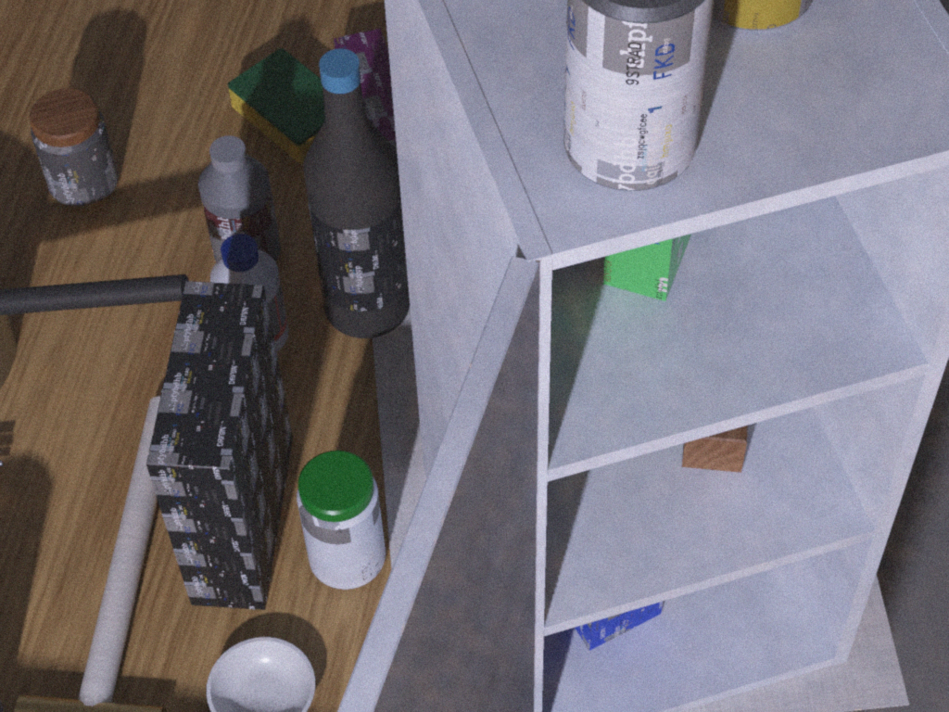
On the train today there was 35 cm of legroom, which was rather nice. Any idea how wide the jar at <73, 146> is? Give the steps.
Depth ≈ 163.4 cm
Endpoints: (39, 158), (108, 136)
Size in the image = √((108 - 39)² + (158 - 136)²) = 72 px
Focal length ≈ 1830 px
Actual size = depth × size in the image / focal length = 163.4 × 72 / 1830 = 6.4 cm
